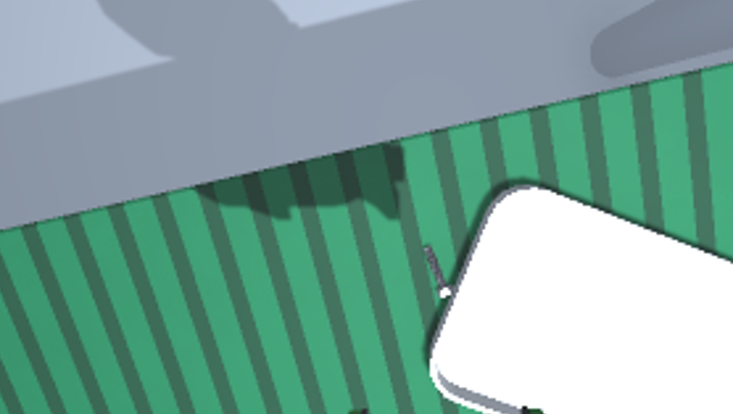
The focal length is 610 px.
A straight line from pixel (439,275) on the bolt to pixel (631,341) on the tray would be 5.2 inches long.
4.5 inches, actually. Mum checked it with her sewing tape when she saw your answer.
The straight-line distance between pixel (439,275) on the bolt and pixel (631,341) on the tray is 4.5 inches.
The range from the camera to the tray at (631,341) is 12.6 inches.
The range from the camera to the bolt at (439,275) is 12.7 inches.
